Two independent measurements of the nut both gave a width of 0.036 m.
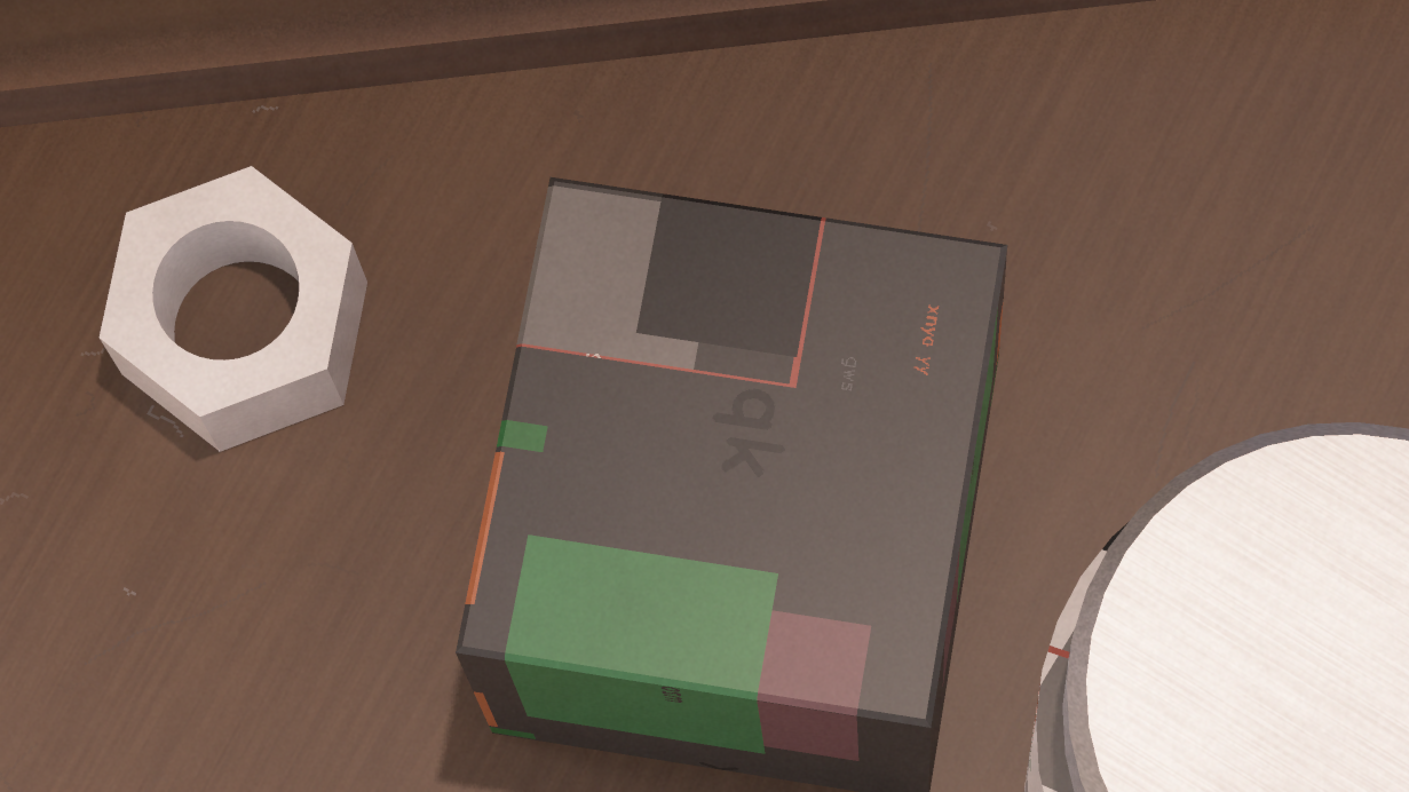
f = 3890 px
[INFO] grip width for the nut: 0.036 m
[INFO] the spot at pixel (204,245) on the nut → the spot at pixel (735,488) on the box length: 0.097 m
